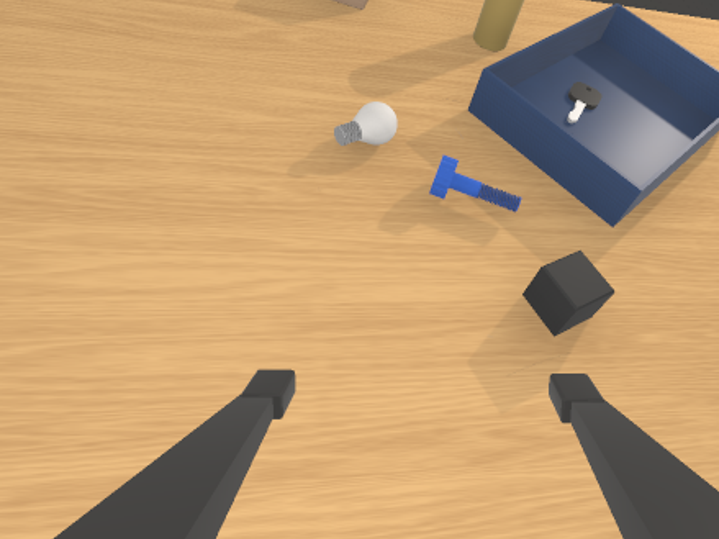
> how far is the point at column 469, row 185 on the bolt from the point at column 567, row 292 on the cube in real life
0.087 m
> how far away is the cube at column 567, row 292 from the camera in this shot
0.277 m
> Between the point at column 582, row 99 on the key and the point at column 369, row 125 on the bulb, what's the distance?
0.178 m
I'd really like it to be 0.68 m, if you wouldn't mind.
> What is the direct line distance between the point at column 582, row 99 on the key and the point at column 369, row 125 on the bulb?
0.178 m
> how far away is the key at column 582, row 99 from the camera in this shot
0.409 m
